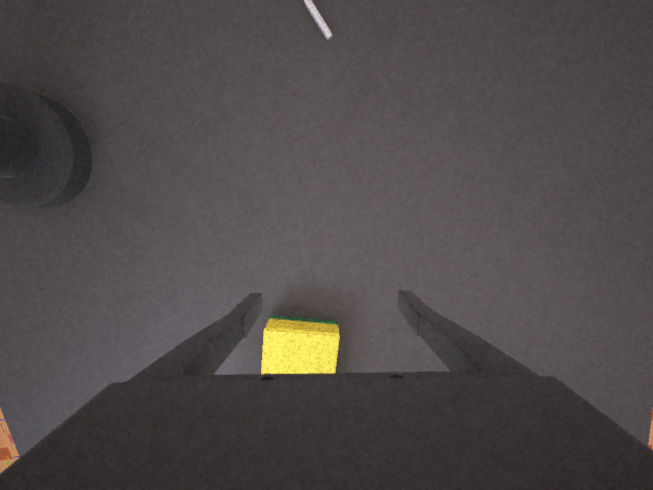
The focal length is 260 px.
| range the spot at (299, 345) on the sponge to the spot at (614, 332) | 301 mm |
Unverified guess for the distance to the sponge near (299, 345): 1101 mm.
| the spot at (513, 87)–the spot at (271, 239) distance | 235 mm |
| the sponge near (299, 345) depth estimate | 221 mm |
